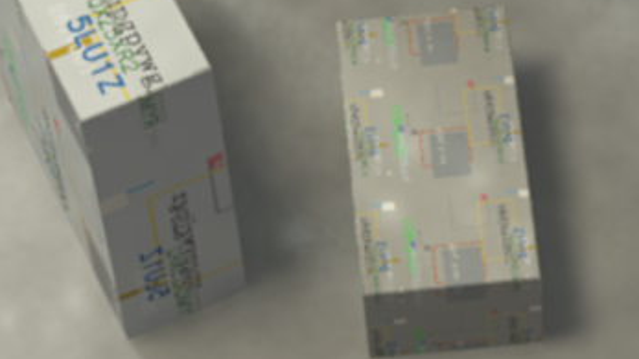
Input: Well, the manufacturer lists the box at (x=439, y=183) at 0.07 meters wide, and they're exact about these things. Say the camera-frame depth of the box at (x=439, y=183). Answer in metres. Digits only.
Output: 1.42
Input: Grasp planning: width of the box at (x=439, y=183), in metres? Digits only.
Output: 0.07
